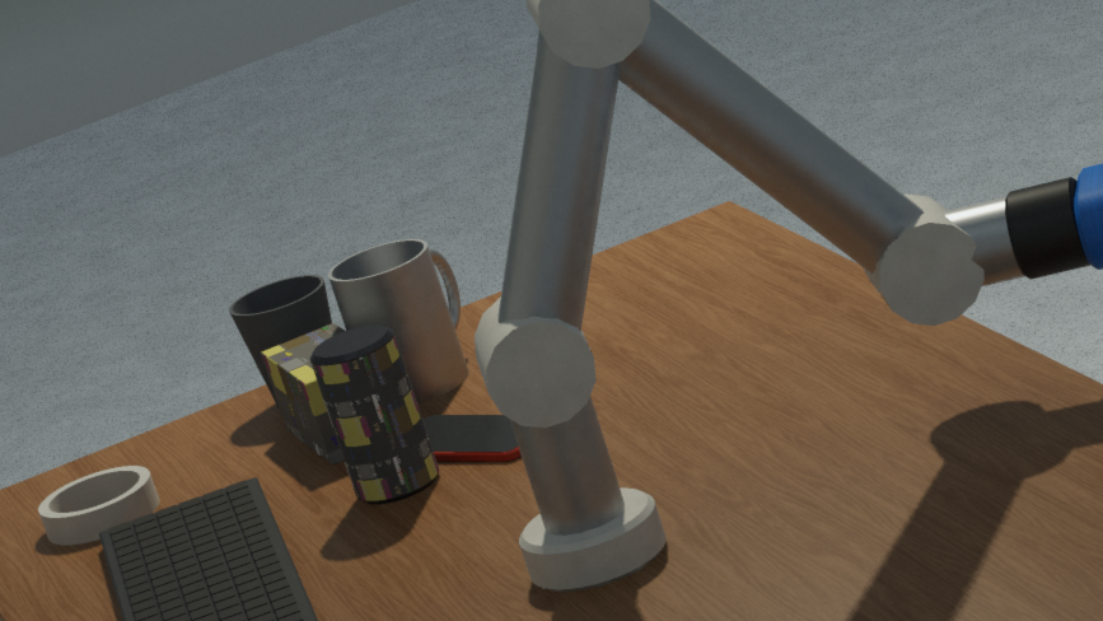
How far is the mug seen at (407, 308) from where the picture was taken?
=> 3.17 m
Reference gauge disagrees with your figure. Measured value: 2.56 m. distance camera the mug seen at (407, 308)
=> 2.56 m
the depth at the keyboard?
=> 2.3 m
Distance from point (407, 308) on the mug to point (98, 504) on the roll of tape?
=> 0.24 m
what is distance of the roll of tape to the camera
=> 2.58 m
